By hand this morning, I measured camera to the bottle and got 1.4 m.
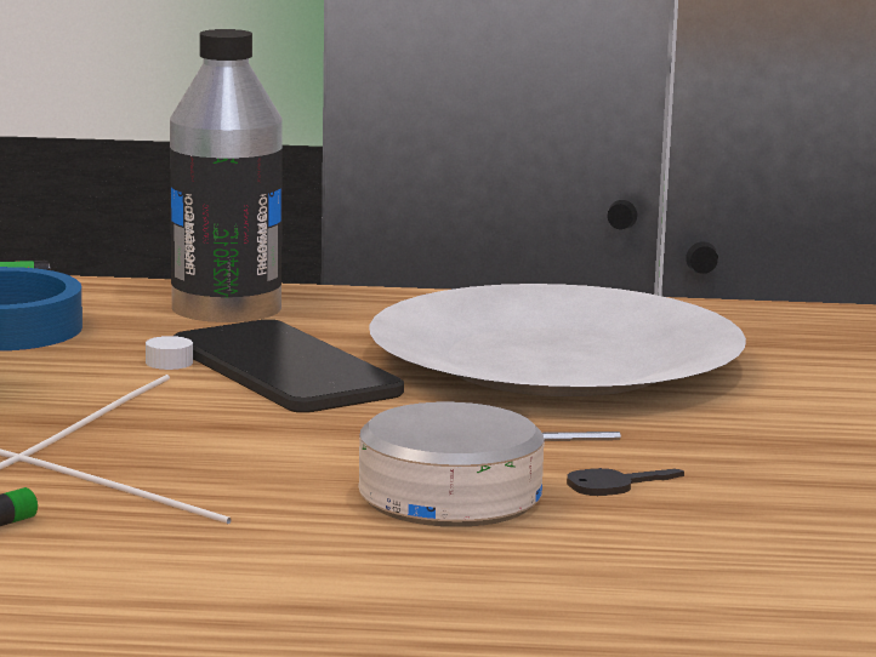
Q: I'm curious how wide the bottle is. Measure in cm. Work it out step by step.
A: Depth = 140.0 cm (your figure)
Endpoints: (170, 175), (282, 175)
Span in the image = 282 - 170 = 112 px
Focal length: about 2530 px
Physical span = depth * span in the image / focal length = 140.0 * 112 / 2530 = 6.2 cm
